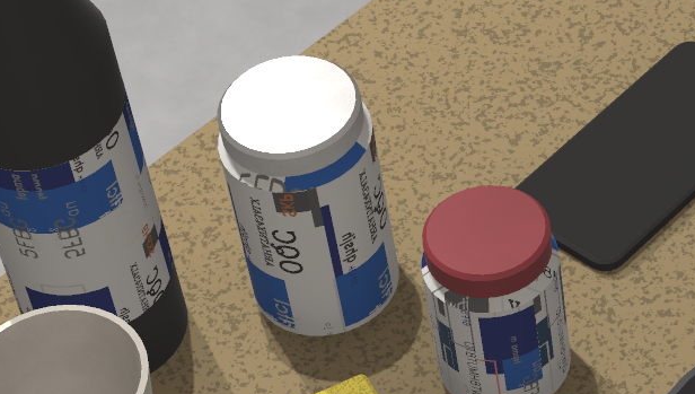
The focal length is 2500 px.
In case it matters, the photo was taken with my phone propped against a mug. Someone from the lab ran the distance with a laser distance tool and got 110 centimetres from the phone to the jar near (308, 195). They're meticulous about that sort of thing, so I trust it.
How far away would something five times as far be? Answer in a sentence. That comes to 550 centimetres.
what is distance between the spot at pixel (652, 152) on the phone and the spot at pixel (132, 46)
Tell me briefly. Straight line: 120 centimetres.
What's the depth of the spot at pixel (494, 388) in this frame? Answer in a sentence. That's 111 centimetres.
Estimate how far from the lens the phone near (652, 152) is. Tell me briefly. 122 centimetres from the camera.
